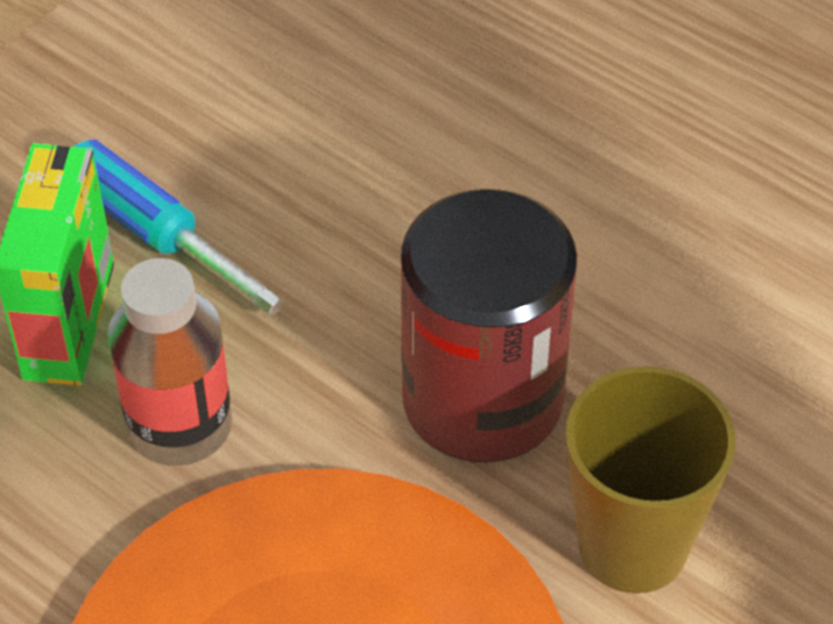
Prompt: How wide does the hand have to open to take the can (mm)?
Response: 71

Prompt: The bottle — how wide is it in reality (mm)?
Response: 47

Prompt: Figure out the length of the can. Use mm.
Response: 125

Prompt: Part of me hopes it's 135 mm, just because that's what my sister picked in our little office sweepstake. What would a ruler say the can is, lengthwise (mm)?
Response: 125

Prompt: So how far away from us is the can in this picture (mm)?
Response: 840

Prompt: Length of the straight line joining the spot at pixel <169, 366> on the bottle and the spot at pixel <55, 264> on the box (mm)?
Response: 69

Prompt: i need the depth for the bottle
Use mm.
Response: 866

